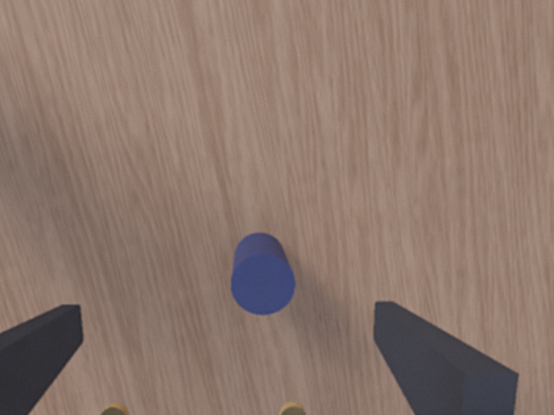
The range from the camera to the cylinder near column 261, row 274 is 13 cm.
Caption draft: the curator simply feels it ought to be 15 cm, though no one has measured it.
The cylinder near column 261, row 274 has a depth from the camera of 13 cm.
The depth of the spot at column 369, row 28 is 16 cm.
